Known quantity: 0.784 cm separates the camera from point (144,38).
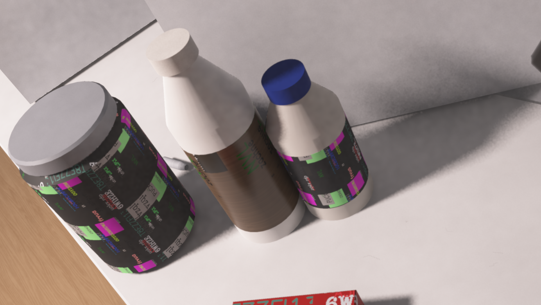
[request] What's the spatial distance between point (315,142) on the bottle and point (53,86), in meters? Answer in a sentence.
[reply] They're about 0.444 meters apart.
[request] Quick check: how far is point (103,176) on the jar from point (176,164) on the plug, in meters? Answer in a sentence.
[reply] I'd say 0.14 meters.
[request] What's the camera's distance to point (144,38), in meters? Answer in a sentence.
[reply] That 0.784 cm doesn't fit this picture. I'd estimate 0.784 meters.
